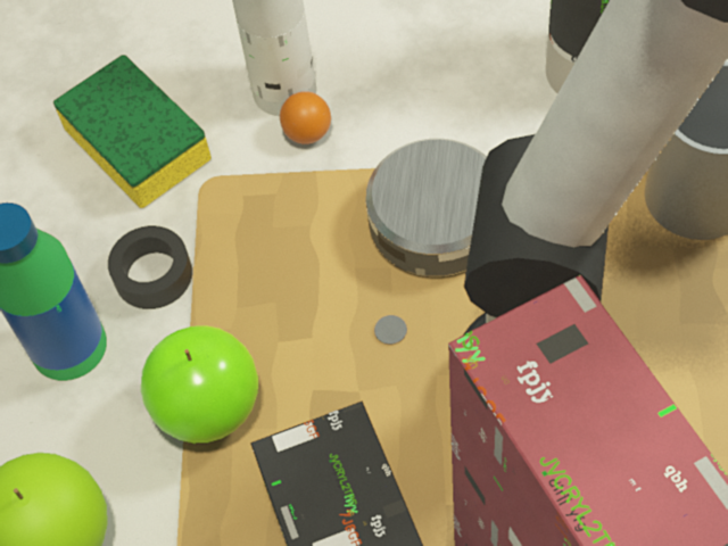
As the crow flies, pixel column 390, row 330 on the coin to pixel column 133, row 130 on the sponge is 214 millimeters.
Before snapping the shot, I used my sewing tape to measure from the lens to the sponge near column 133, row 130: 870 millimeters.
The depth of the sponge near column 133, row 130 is 870 millimeters.
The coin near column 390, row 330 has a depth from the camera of 814 millimeters.
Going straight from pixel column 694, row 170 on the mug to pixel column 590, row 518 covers 376 millimeters.
